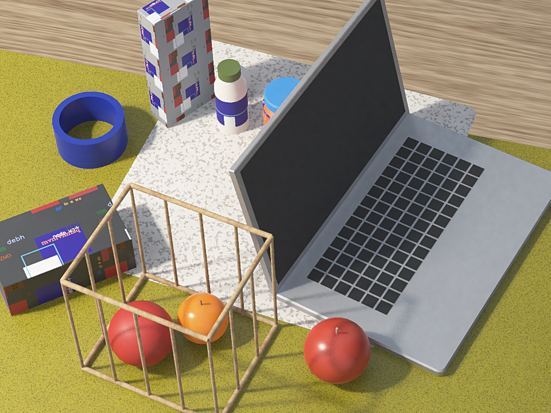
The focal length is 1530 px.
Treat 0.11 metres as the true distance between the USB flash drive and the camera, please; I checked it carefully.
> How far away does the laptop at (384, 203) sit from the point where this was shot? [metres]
about 1.95 metres
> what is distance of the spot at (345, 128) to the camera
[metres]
about 1.91 metres
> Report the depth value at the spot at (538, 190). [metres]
about 1.95 metres
